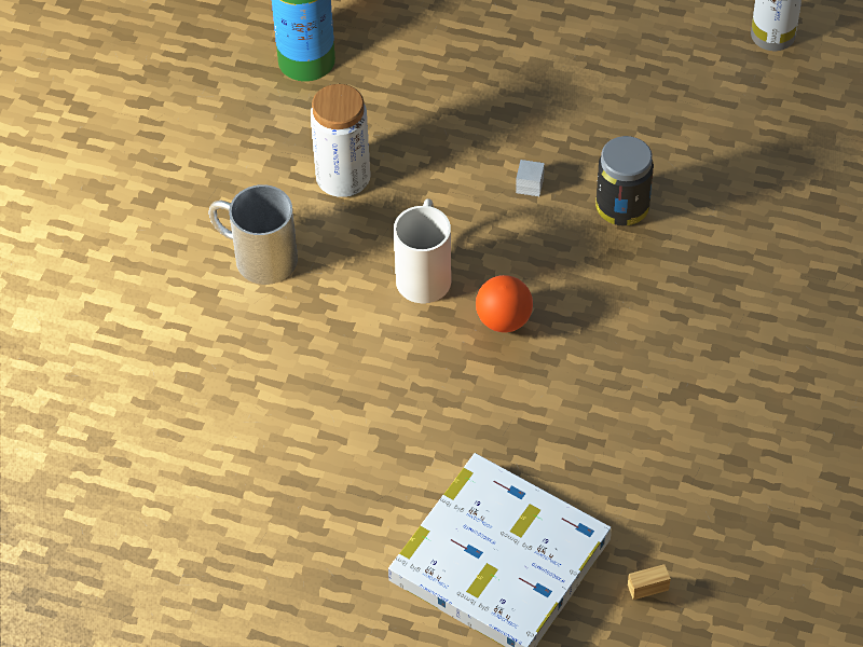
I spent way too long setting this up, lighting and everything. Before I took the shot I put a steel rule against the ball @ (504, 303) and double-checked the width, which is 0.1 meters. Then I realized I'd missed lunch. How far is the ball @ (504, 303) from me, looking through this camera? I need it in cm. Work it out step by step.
Physical span = 10.0 cm, as given
Endpoints: (476, 303), (532, 303)
Apparent span = 532 − 476 = 56 px
Focal length ≈ 2390 px
Depth = focal length × physical span ÷ apparent span = 2390 × 10.0 ÷ 56 = 426.8 cm
